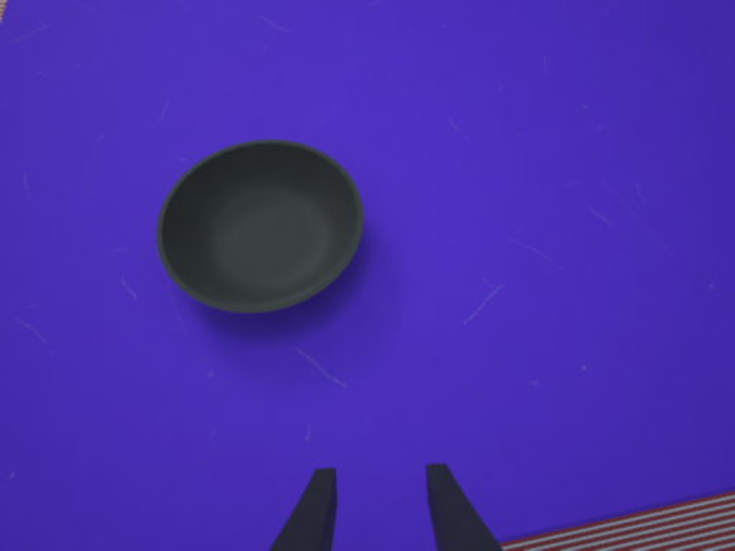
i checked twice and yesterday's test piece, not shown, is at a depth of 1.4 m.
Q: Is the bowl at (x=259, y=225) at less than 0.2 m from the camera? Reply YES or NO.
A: NO
